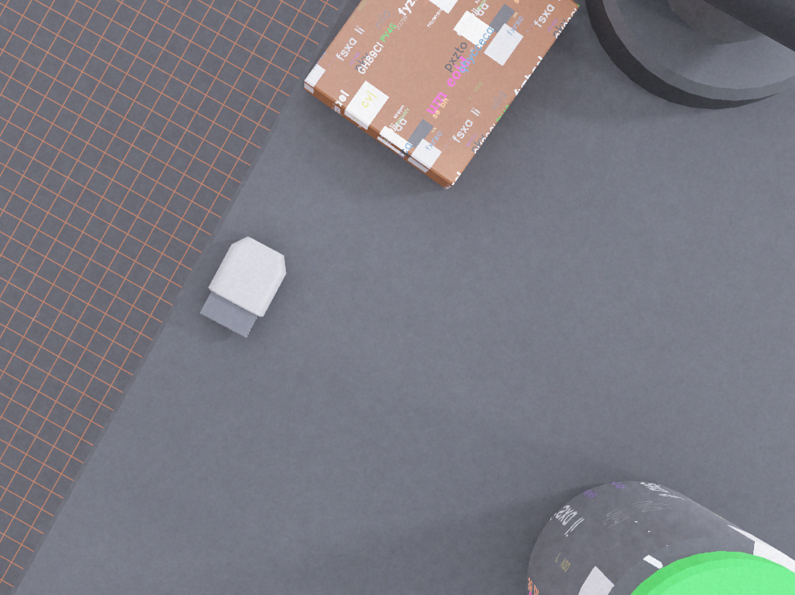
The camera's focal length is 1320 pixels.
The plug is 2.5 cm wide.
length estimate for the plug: 3.6 cm.
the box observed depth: 52.4 cm.
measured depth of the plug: 53.4 cm.
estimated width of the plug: 2.5 cm.
